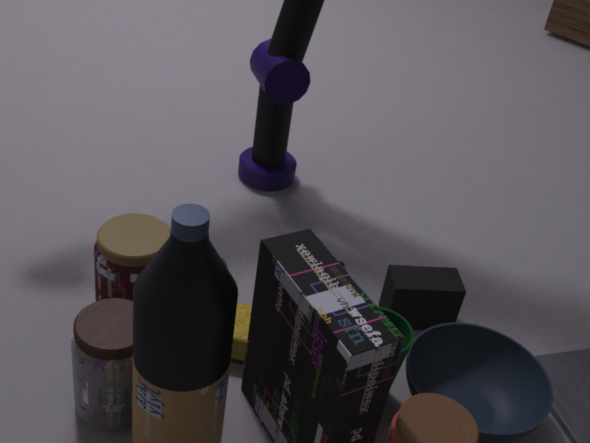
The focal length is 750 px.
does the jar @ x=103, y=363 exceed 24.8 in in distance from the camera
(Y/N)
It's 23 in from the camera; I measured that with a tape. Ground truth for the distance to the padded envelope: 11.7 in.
N.
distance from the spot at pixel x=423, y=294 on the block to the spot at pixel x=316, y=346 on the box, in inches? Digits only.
9.7
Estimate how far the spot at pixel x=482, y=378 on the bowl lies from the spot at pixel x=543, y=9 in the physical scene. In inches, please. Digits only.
48.9
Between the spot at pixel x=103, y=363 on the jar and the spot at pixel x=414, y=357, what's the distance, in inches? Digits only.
11.4
